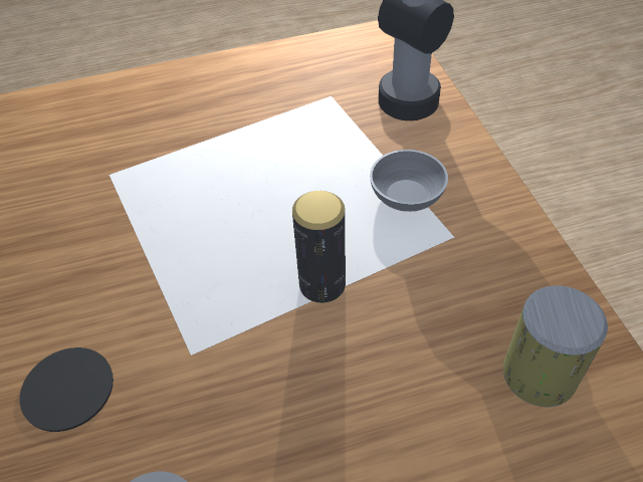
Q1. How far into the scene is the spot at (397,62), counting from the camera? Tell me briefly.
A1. Somewhere near 89.8 centimetres.

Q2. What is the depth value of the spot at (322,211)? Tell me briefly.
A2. It's 65.2 centimetres away.

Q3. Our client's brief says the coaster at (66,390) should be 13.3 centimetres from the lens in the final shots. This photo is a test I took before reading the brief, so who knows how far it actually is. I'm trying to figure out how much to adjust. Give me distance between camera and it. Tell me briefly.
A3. The depth is 67.9 centimetres.

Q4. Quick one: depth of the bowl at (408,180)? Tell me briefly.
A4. That's 85.9 centimetres.

